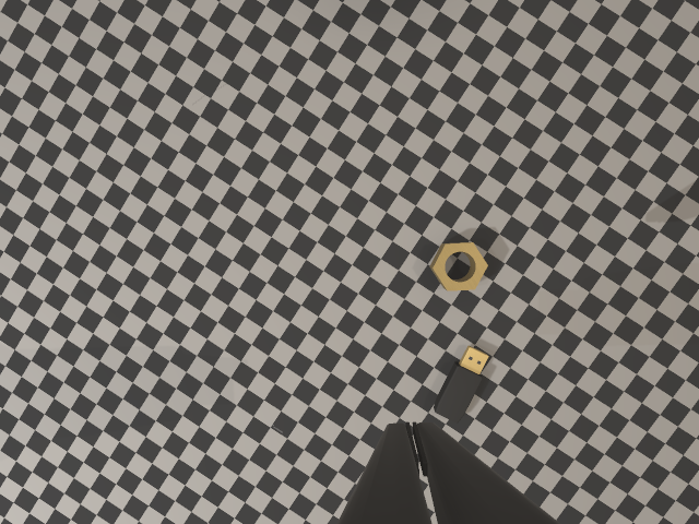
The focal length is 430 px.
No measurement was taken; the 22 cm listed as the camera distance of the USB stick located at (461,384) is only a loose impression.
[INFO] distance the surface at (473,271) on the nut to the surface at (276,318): 12 cm.
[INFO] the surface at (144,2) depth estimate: 25 cm.
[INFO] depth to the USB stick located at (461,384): 24 cm.
